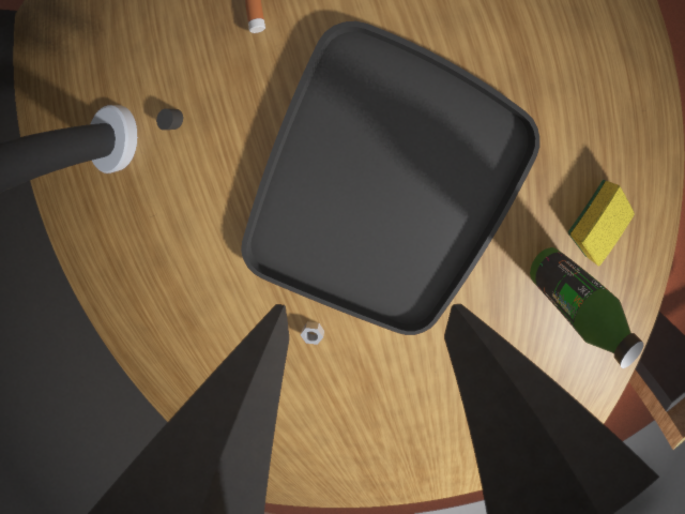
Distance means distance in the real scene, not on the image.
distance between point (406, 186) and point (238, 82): 20.8 centimetres
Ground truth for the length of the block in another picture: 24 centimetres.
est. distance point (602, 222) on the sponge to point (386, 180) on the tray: 26.9 centimetres
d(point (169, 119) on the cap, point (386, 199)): 25.1 centimetres
